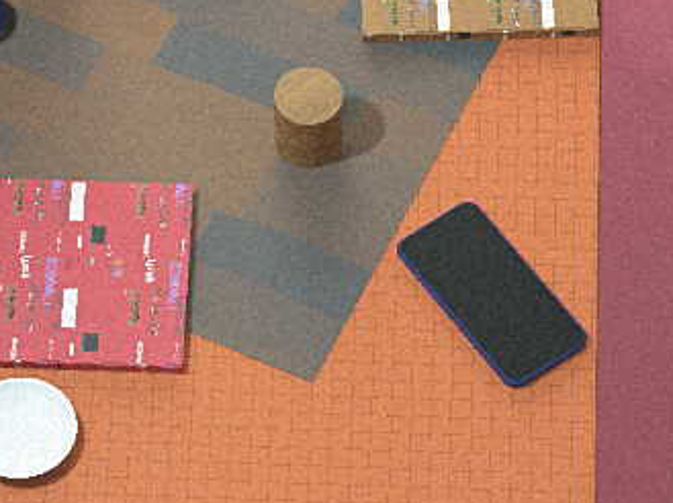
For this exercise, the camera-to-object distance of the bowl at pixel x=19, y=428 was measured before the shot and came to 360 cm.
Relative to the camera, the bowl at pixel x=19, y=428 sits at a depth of 360 cm.
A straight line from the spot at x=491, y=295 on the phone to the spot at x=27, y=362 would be 35 cm long.
